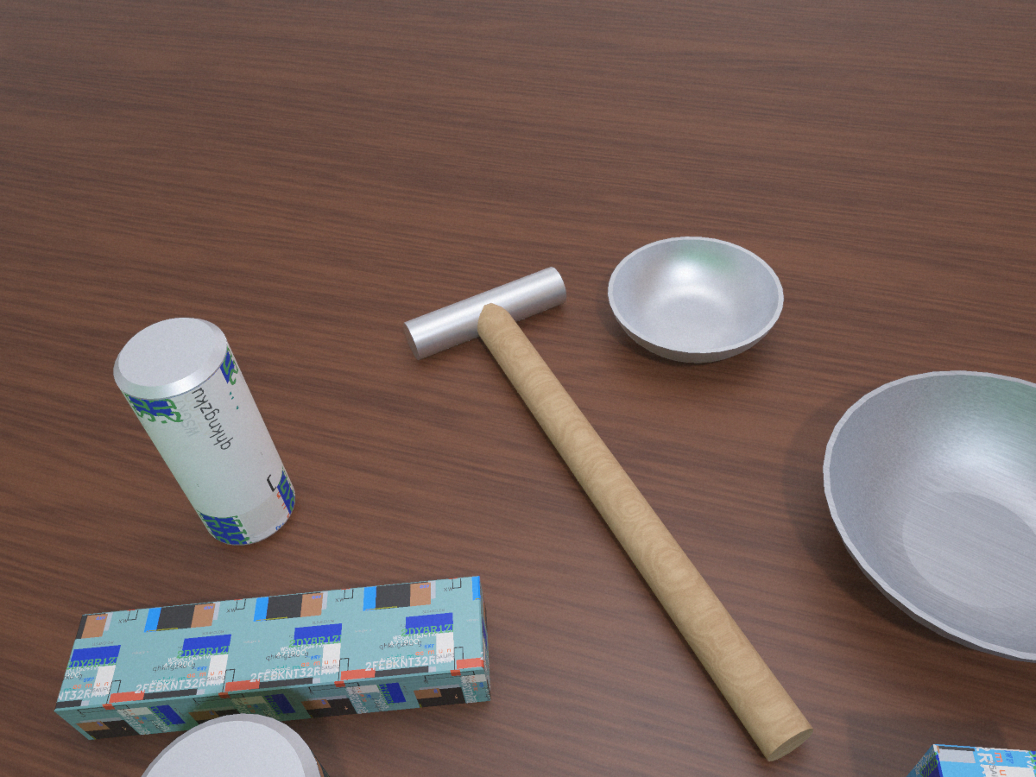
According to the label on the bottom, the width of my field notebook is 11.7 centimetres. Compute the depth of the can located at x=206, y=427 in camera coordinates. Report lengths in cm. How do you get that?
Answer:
Physical size ~ 5.1 cm
Endpoints: (164, 458), (255, 402)
Size in pixels = sqrt((255 - 164)**2 + (458 - 402)**2) = 107 px
Focal length ~ 860 px
Depth = focal length * physical size / size in pixels = 860 * 5.1 / 107 = 41.0 cm
